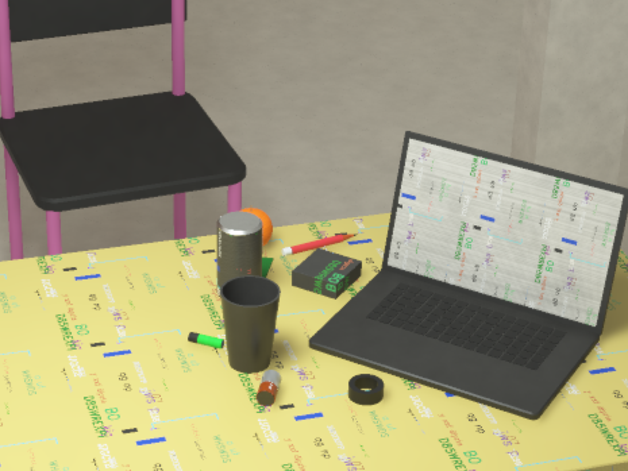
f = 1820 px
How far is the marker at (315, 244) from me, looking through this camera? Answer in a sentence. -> The marker at (315, 244) has a depth from the camera of 2.78m.
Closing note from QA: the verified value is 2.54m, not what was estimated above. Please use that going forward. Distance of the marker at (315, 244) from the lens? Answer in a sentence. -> The marker at (315, 244) has a depth from the camera of 2.54m.
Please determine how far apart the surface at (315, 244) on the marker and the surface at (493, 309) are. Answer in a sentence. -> Going straight from the surface at (315, 244) on the marker to the surface at (493, 309) covers 0.29m.
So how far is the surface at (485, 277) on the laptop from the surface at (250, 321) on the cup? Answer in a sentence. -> Measured point to point, the surface at (485, 277) on the laptop and the surface at (250, 321) on the cup are 0.36m apart.
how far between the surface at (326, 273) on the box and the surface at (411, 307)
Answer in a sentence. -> The direct distance between the surface at (326, 273) on the box and the surface at (411, 307) works out to 0.13m.
